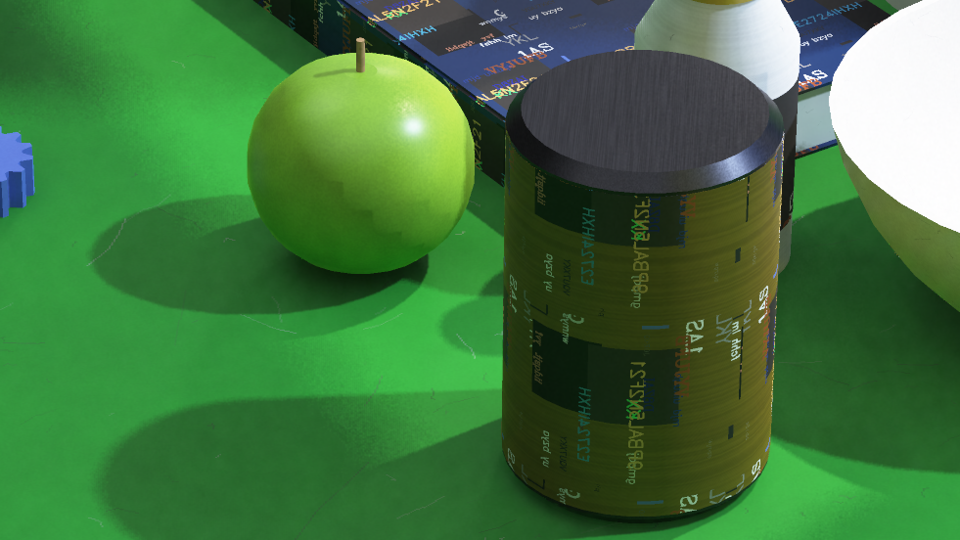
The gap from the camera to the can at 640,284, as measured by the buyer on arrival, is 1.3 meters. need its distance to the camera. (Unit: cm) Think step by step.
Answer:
Distance ≈ 130.0 cm (as stated)
Answer: 130.0 cm
